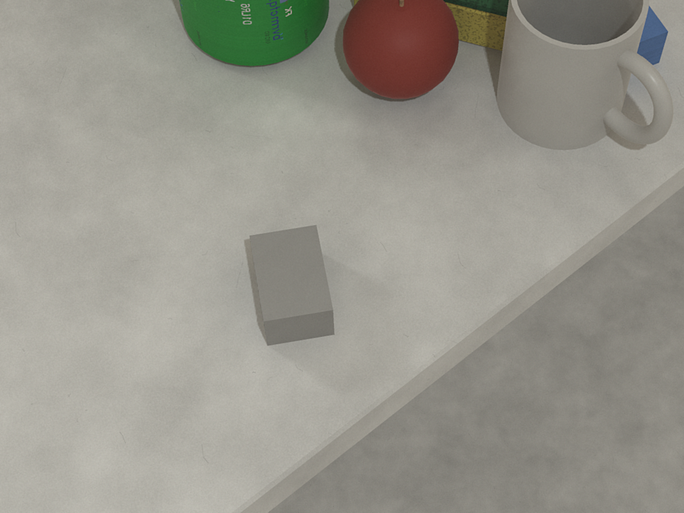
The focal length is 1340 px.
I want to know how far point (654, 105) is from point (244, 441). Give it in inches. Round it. 11
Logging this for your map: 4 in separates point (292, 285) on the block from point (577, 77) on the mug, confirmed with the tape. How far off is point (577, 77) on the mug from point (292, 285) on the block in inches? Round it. 4
